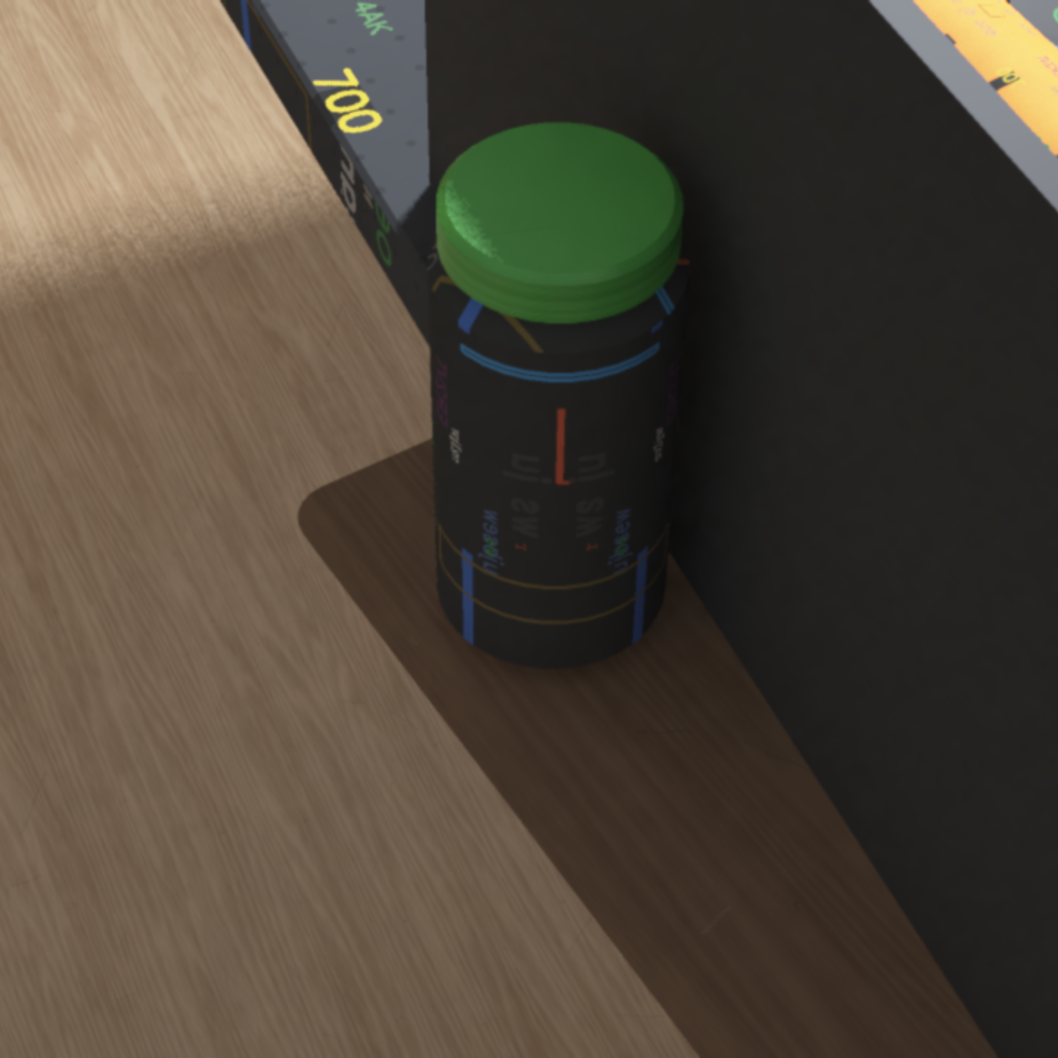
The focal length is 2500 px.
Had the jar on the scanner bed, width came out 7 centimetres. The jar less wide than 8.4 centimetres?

yes

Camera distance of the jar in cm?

67.4 centimetres

